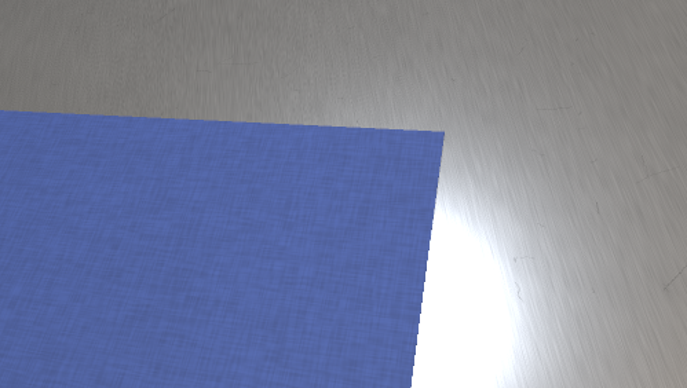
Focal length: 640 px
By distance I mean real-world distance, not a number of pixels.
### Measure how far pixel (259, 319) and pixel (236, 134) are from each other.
About 11.7 centimeters

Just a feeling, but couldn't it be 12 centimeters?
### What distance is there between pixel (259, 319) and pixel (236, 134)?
About 11.7 centimeters

